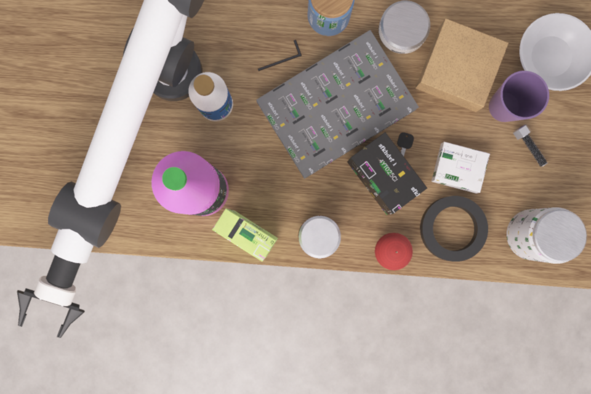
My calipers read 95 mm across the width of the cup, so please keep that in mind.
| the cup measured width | 95 mm |
